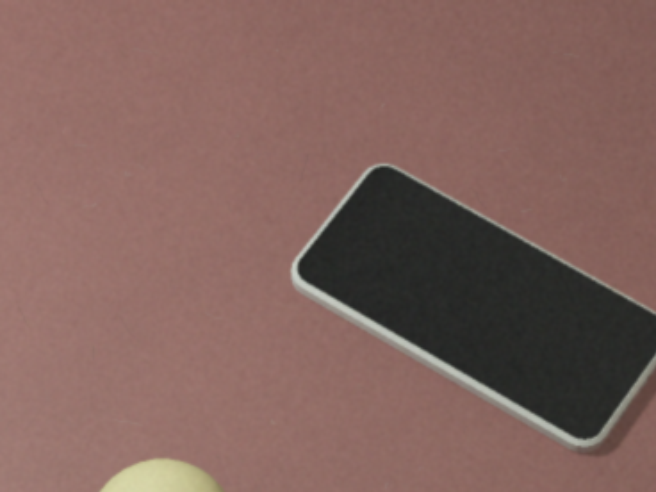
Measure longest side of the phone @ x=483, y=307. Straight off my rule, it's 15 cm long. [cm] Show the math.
True size ≈ 15.0 cm (given)
There's nothing to calculate: the length is 15.0 cm.
